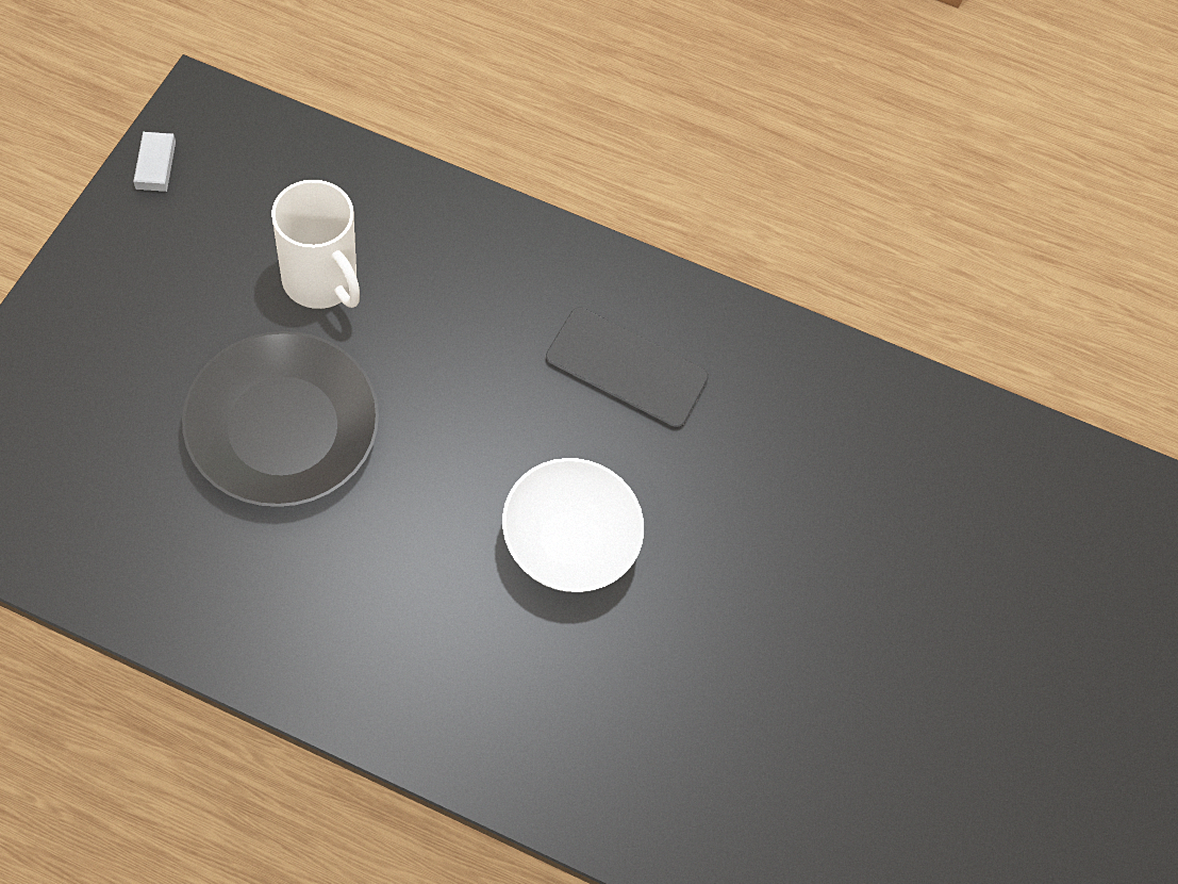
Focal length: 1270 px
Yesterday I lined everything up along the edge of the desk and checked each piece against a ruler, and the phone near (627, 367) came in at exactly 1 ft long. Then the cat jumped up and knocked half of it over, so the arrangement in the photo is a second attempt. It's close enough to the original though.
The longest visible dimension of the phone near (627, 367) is 1 ft.
